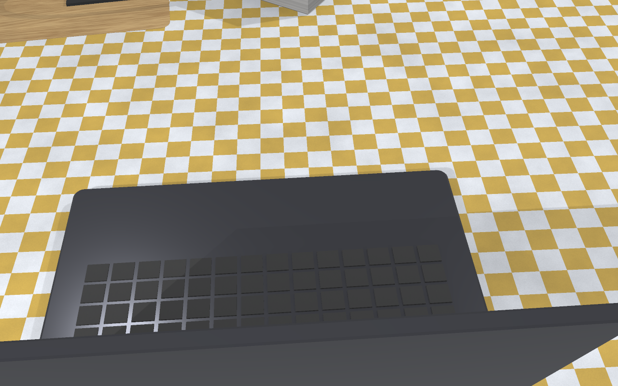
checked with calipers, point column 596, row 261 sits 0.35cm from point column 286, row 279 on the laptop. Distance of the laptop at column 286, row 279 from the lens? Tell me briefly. That's 52.2cm.
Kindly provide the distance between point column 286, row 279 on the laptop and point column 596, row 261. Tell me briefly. 0.35cm can't be right. It looks like about 23.7cm.
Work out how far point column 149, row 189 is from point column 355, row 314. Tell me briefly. approx 20.7cm
